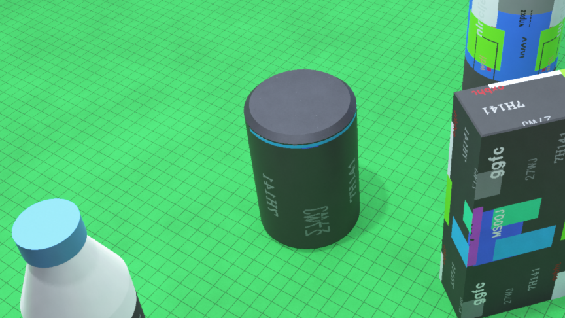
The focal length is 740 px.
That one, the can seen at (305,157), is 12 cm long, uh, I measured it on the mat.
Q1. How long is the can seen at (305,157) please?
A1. 12 cm

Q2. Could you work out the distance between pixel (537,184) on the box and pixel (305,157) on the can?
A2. 13.6 cm

